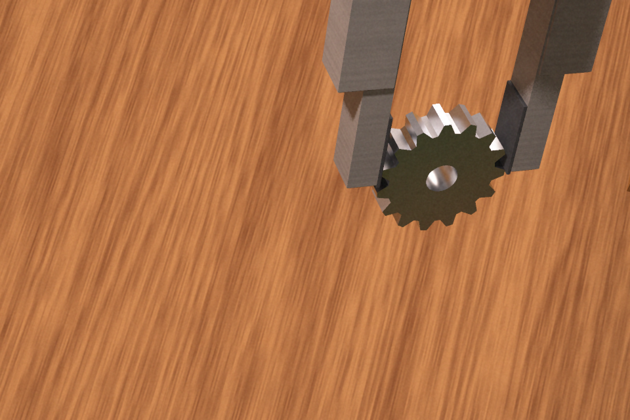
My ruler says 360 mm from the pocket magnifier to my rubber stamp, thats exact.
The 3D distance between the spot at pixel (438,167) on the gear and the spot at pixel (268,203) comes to 1348 mm.
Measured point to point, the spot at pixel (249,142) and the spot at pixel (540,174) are 372 mm apart.
